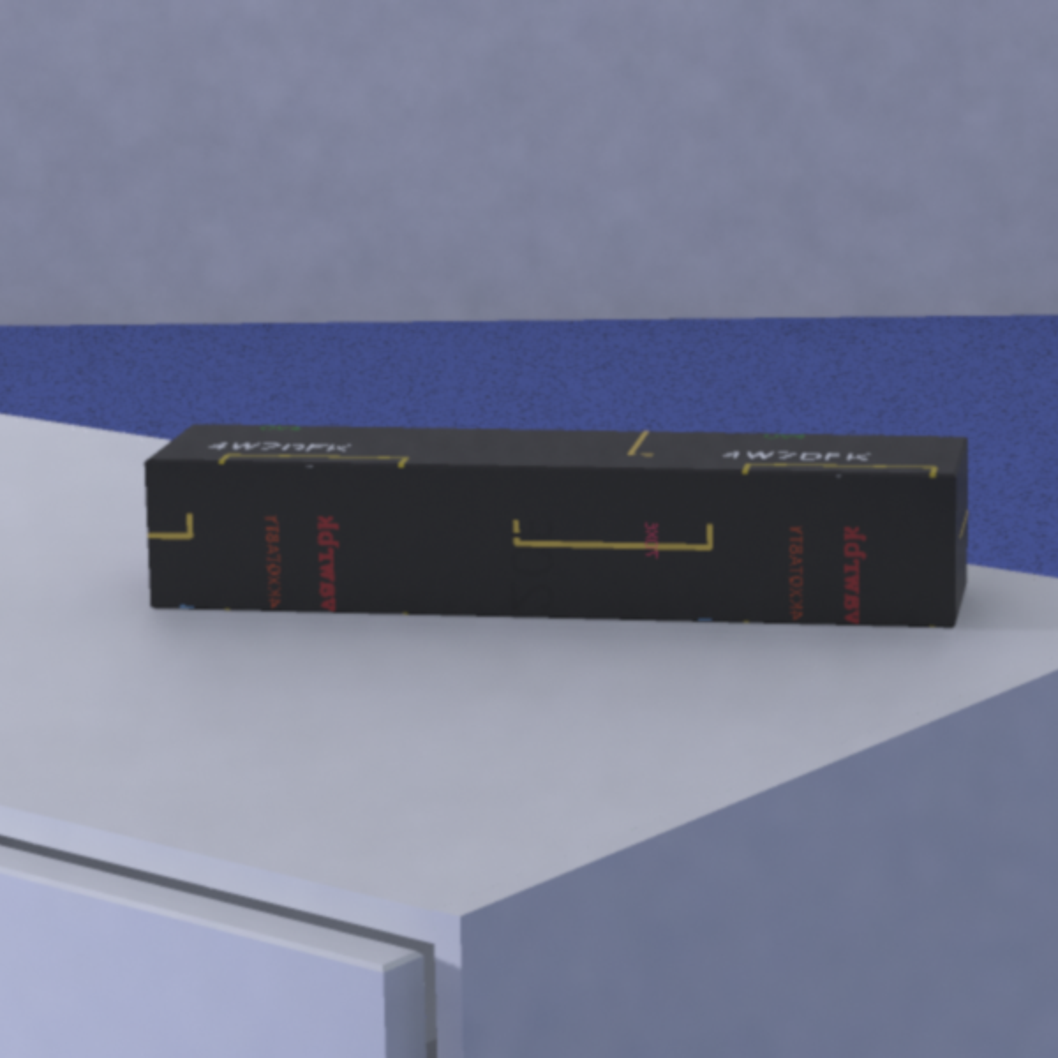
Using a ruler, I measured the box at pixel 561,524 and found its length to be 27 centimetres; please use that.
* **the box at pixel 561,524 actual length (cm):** 27
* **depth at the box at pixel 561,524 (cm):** 124
